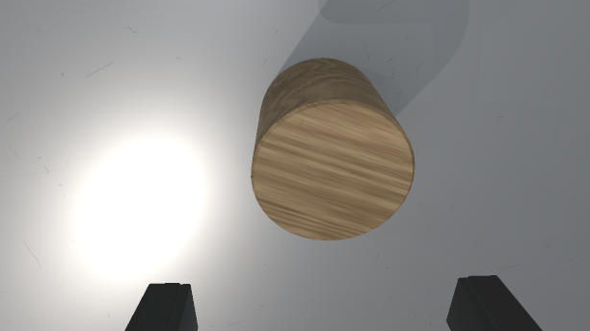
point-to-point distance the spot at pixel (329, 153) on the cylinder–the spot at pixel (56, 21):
139 mm
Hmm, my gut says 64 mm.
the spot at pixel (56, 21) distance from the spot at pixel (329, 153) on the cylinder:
139 mm
